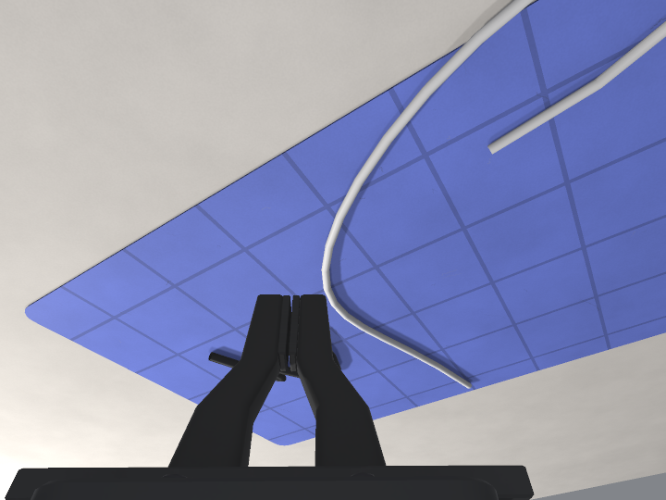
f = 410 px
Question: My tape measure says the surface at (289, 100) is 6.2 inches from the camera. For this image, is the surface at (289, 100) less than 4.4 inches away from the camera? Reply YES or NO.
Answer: NO.

